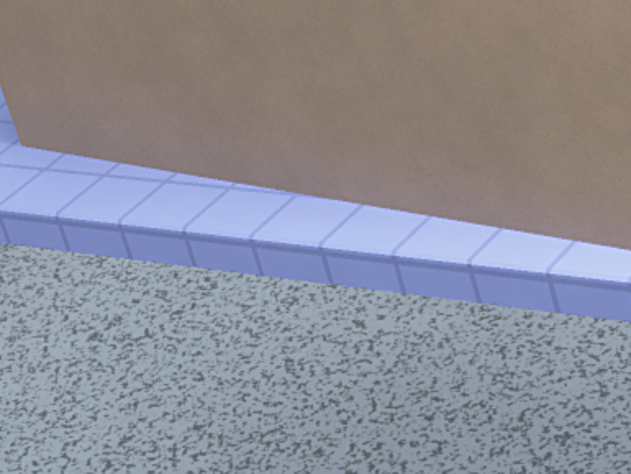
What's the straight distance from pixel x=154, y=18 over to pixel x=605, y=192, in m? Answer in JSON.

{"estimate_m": 0.34}

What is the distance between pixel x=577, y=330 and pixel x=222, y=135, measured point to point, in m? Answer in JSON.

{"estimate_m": 1.02}

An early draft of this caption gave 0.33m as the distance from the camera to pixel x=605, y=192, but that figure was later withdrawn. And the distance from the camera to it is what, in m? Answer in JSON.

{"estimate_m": 1.43}

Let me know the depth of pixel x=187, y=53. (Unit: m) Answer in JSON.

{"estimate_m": 1.61}

